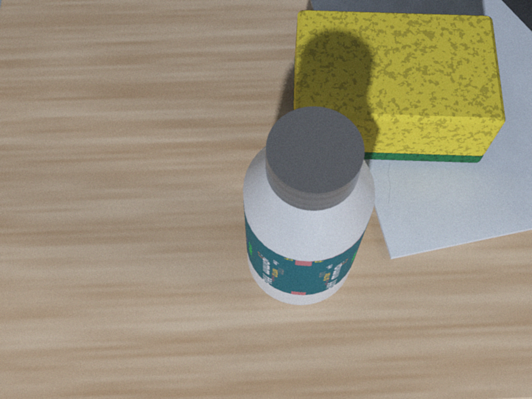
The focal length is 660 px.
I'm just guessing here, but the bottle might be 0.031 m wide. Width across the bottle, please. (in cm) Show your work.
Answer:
Distance ≈ 22.3 cm
Edge pixels: (243, 205), (373, 205)
Apparent size = 373 − 243 = 130 px
Physical size = distance × apparent size ÷ focal length = 22.3 × 130 ÷ 660 = 4.4 cm
